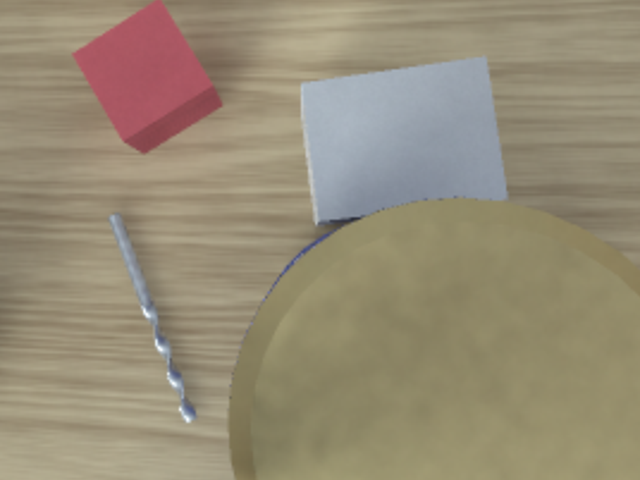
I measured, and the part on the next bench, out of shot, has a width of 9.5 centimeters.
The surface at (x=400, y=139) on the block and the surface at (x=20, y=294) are 12.8 centimeters apart.
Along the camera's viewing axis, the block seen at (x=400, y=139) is 19.1 centimeters out.
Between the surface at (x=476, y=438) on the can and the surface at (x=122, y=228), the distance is 13.8 centimeters.
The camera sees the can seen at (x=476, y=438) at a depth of 12.1 centimeters.
